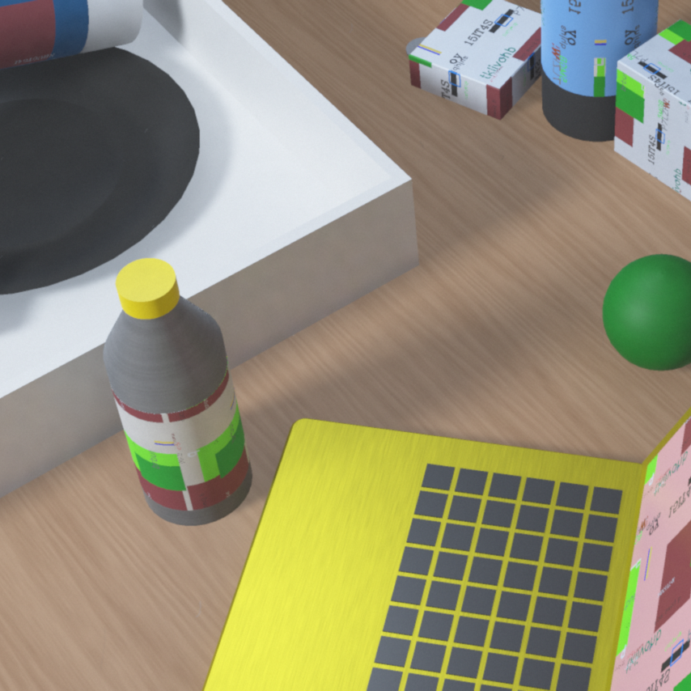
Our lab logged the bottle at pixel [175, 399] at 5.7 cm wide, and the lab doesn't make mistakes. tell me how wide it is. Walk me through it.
Actual span = 5.7 cm (your figure)
There's nothing to calculate: the width is 5.7 cm.
